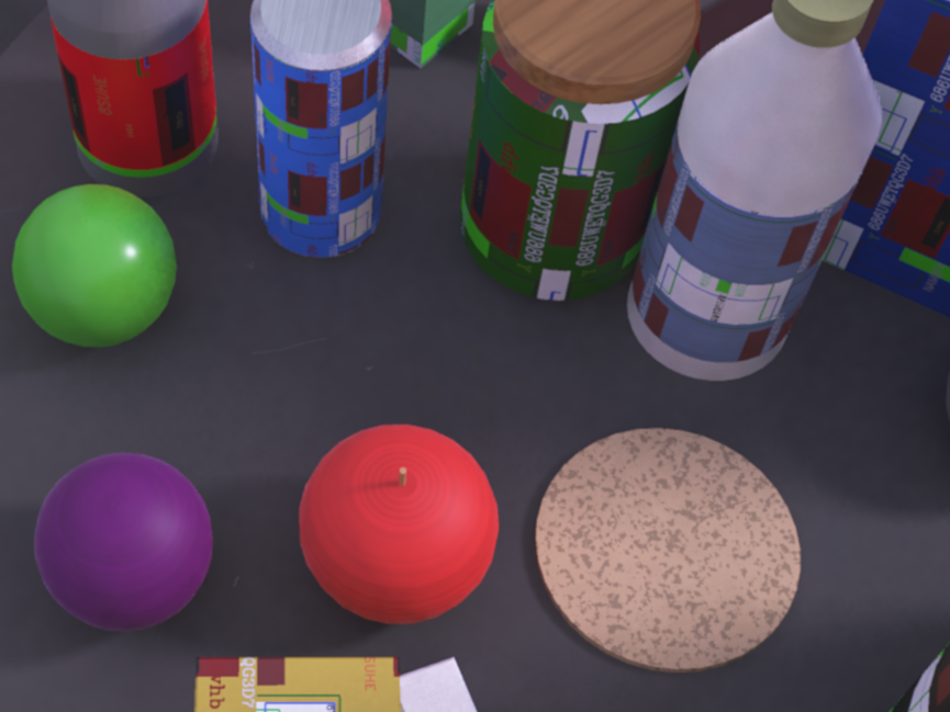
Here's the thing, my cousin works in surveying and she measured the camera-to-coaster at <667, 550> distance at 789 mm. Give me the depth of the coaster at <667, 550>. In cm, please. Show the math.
Distance = 78.9 cm (given)
No estimate is needed, so the answer is 78.9 cm.
